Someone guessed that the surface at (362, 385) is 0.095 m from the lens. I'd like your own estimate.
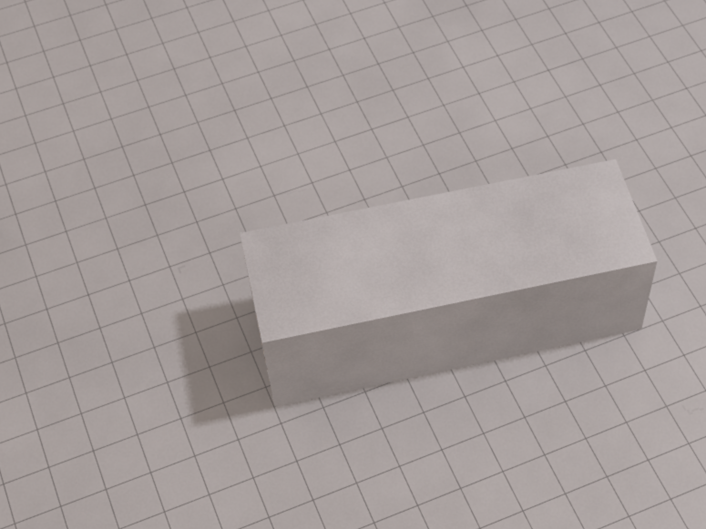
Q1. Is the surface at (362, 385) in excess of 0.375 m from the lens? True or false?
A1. True.

